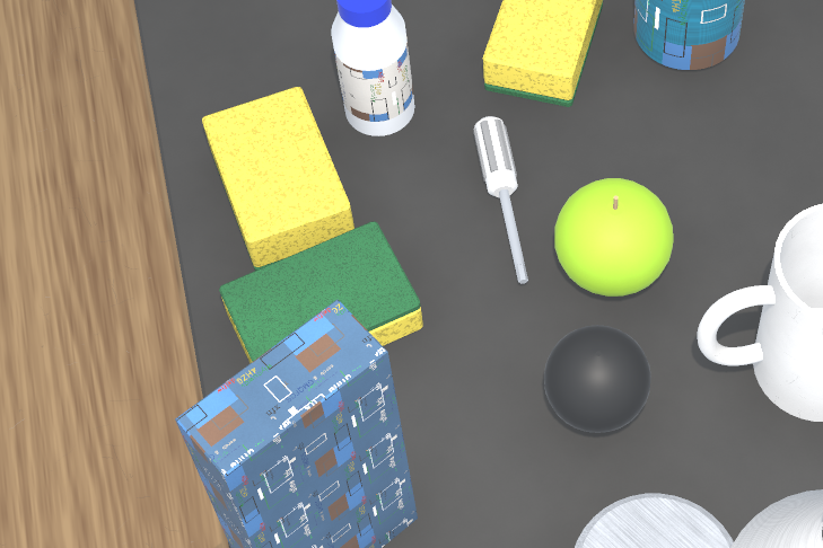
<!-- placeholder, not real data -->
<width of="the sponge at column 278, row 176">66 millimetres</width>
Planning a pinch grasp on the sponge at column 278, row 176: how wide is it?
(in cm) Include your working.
Distance: about 94.5 cm
Edges: (227, 194), (329, 156)
Span in pixels = sqrt((329 - 227)^2 + (194 - 156)^2) = 109 px
Focal length: about 1670 px
Physical span = distance * span in pixels / focal length = 94.5 * 109 / 1670 = 6.2 cm
